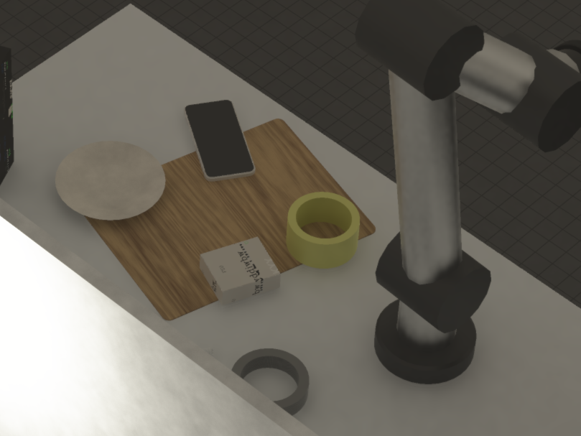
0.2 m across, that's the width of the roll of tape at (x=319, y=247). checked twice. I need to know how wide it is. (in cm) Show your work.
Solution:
True size: about 20.0 cm (from the question)
Answer: 20.0 cm
